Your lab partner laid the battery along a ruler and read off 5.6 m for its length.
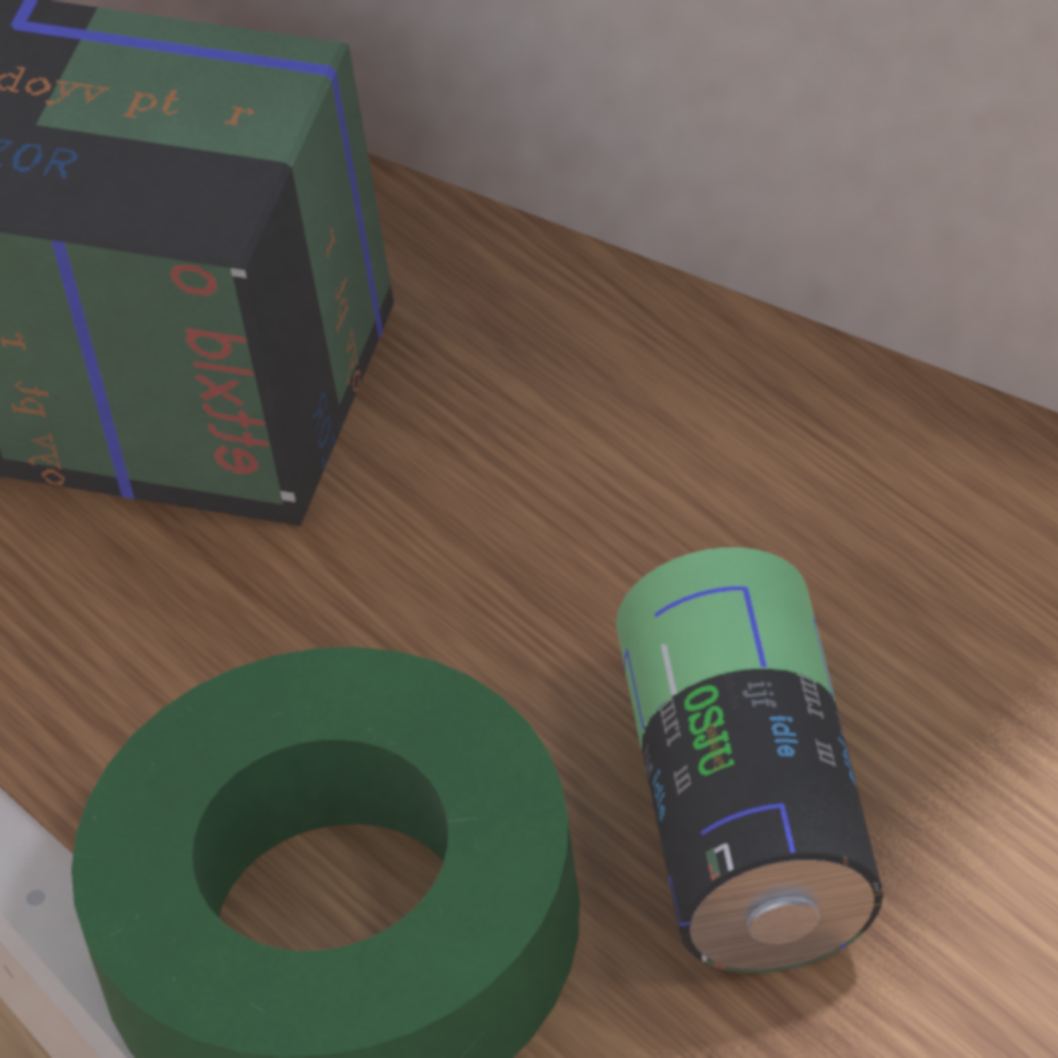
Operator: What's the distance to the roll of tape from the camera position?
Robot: 47.1 cm or so.
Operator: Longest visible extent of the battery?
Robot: Roughly 5.6 cm. The 5.6 m figure must have the wrong number or unit.
